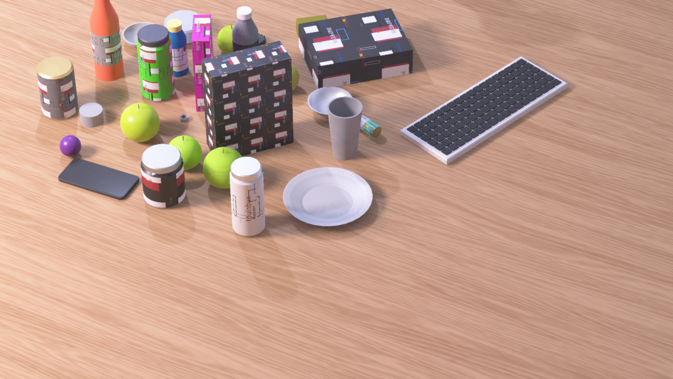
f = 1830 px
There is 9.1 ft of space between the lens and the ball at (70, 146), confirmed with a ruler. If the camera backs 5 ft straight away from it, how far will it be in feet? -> It works out to 14.1 ft.
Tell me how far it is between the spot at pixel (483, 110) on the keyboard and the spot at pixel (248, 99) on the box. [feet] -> I get 1.3 ft.
